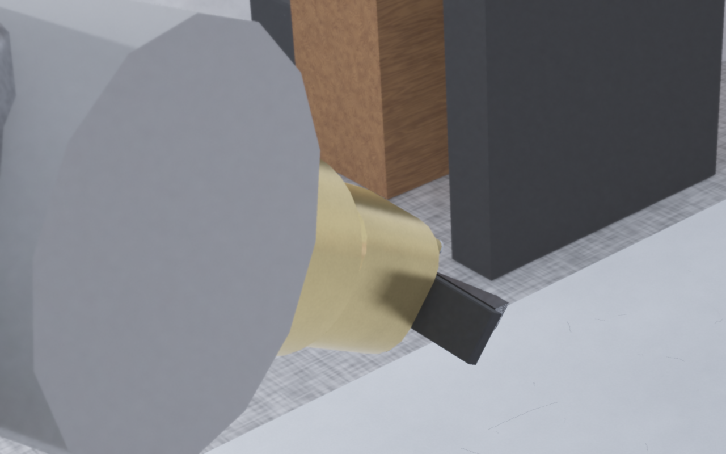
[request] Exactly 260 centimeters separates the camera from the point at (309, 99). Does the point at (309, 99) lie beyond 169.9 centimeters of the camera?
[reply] yes
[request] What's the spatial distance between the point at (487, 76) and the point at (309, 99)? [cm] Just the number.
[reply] 52.4
